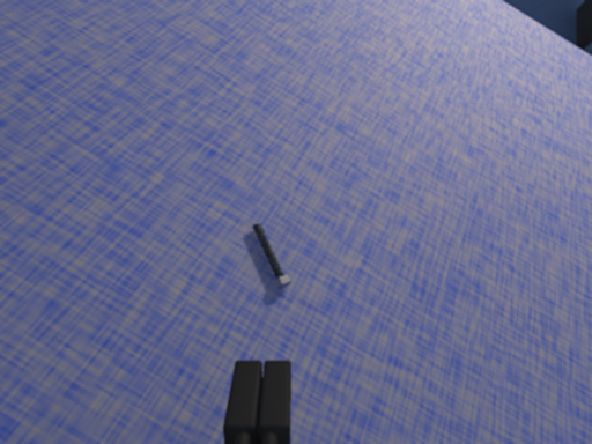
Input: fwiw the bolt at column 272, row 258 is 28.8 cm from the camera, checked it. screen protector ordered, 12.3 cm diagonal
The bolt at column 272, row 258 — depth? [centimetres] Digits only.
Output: 28.8
